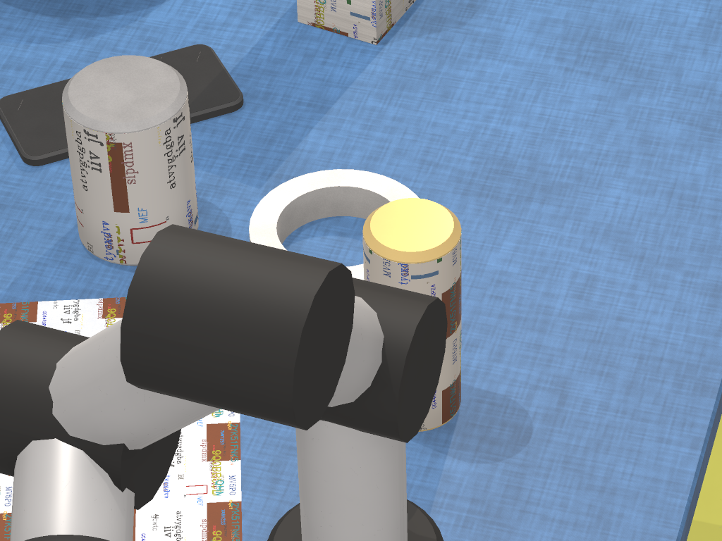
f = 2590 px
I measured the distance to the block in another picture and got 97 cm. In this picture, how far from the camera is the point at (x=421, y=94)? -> Around 170 cm.
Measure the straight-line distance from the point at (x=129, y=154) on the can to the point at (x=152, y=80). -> Roughly 5 cm.
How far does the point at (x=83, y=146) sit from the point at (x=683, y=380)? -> About 37 cm.
